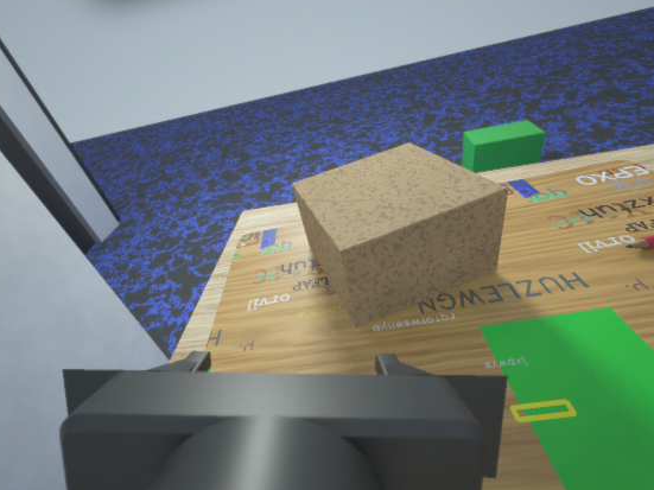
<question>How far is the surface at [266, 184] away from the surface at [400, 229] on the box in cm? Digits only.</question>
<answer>193.7</answer>
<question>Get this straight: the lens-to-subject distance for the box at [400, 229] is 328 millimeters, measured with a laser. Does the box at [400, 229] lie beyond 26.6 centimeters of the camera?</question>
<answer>yes</answer>
